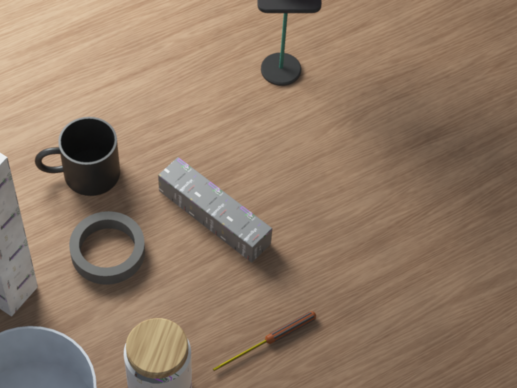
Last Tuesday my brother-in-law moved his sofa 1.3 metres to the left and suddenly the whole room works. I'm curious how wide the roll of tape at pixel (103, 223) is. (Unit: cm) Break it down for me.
Depth ≈ 168.3 cm
Endpoints: (70, 250), (144, 245)
Span in the image = √((144 - 70)² + (250 - 245)²) = 74 px
Focal length ≈ 1240 px
Actual span = depth · span in the image / focal length = 168.3 · 74 / 1240 = 10.0 cm
